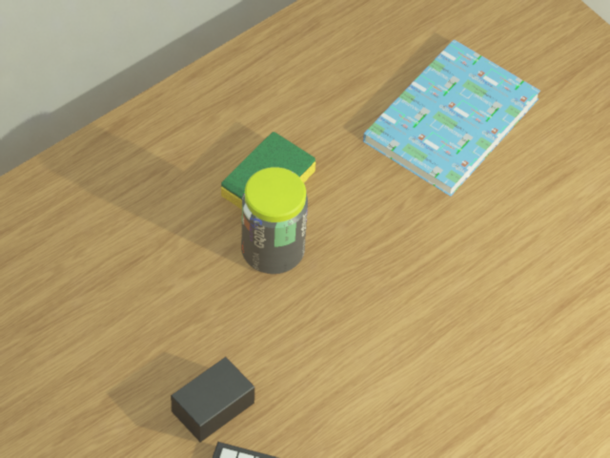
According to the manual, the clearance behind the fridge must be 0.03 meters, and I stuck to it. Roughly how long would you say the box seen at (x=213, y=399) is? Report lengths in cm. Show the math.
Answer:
Depth ≈ 221.1 cm
Endpoints: (181, 422), (244, 376)
Span in pixels = sqrt((244 - 181)^2 + (422 - 376)^2) = 78 px
Focal length ≈ 1970 px
Actual span = depth * span in pixels / focal length = 221.1 * 78 / 1970 = 8.8 cm
